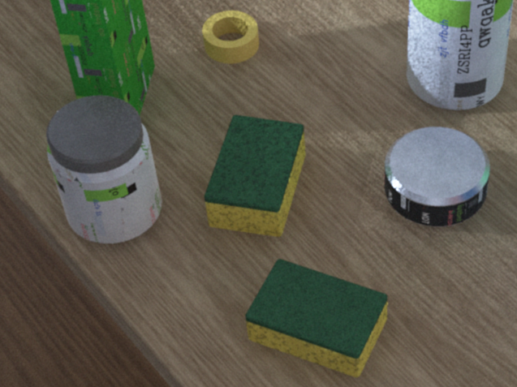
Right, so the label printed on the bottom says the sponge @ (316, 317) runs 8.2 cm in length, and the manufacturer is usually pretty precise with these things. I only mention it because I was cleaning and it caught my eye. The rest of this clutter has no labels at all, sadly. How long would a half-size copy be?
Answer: 4.1 cm
